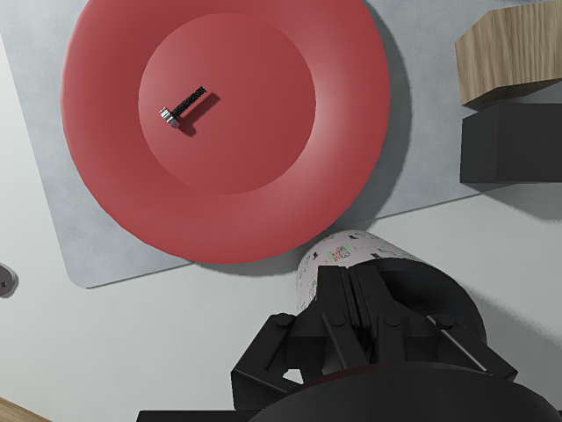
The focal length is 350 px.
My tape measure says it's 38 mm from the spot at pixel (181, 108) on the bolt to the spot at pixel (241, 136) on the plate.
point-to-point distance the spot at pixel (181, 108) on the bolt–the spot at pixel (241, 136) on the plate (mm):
38
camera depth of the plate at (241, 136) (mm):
212
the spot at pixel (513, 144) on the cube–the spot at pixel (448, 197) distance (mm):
49
